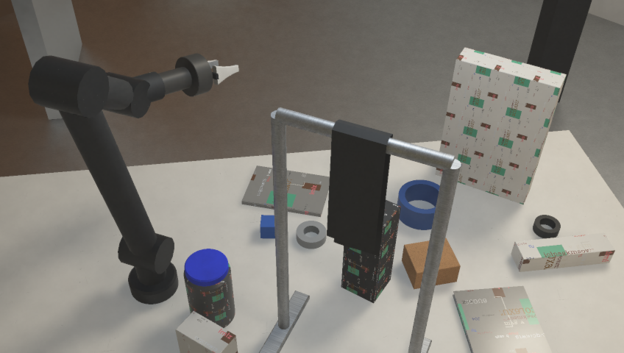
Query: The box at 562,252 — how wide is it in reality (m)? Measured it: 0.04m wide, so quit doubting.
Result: 0.04m
